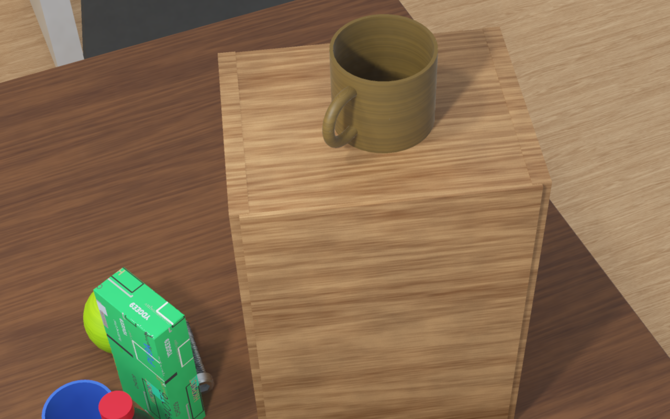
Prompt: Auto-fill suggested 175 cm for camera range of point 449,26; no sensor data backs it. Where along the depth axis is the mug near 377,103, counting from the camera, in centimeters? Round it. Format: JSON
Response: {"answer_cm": 90}

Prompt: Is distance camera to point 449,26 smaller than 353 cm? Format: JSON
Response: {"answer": true}

